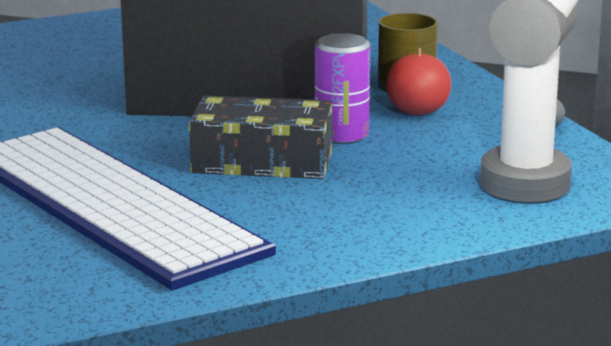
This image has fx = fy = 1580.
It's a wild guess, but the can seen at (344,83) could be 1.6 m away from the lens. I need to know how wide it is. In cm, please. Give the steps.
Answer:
Distance from the camera ≈ 190.4 cm
Edges: (315, 88), (369, 88)
Size in pixels = 369 − 315 = 54 px
True size = distance from the camera × size in pixels / focal length = 190.4 × 54 / 1580 = 6.5 cm
